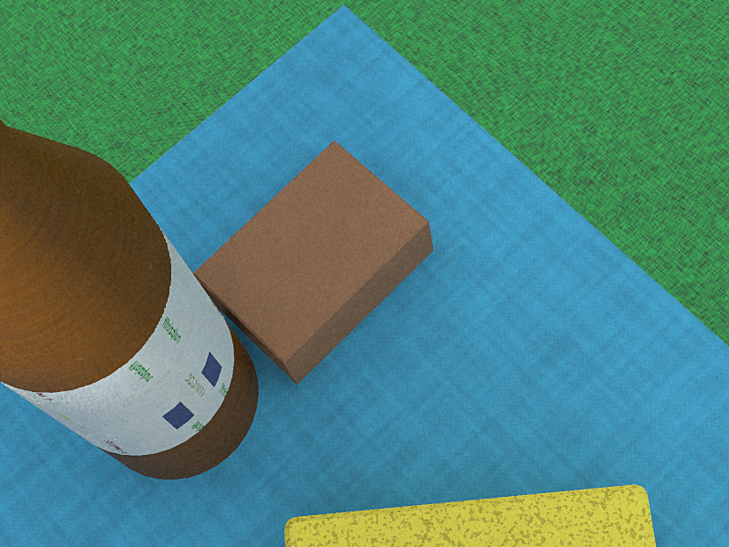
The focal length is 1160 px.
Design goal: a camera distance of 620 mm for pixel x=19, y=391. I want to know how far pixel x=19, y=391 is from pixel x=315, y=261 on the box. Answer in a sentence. Going straight from pixel x=315, y=261 on the box to pixel x=19, y=391 covers 125 mm.
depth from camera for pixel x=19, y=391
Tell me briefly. The z-distance from the camera to pixel x=19, y=391 is 303 mm.
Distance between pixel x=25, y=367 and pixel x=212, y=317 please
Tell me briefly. Between pixel x=25, y=367 and pixel x=212, y=317, the distance is 82 mm.
